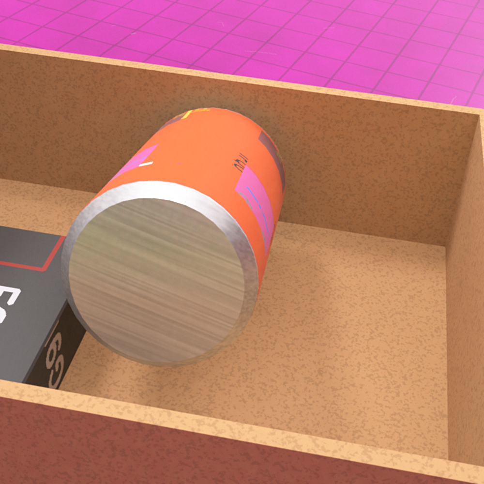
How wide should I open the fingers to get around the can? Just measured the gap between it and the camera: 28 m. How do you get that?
28 m can't be right, so I'll go by the picture.
Depth ≈ 28.1 cm
Edges: (116, 174), (254, 306)
Size in the image = √((254 - 116)² + (306 - 174)²) = 191 px
Focal length ≈ 850 px
True size = depth × size in the image / focal length = 28.1 × 191 / 850 = 6.3 cm
